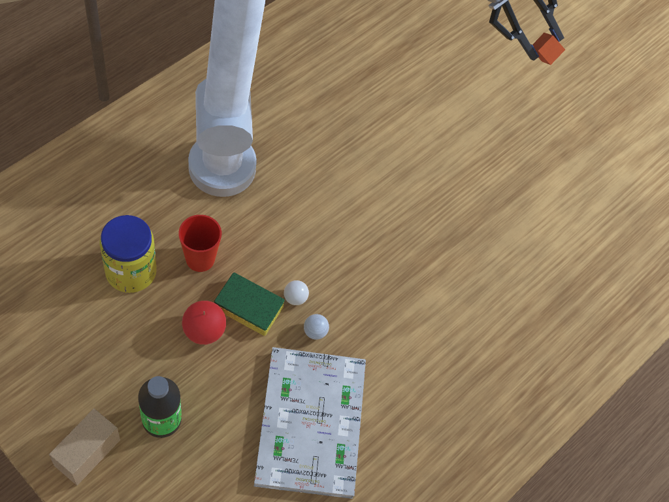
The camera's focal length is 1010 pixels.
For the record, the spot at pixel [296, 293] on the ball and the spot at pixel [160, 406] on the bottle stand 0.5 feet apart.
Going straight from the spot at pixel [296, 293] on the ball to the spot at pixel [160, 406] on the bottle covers 0.5 feet.
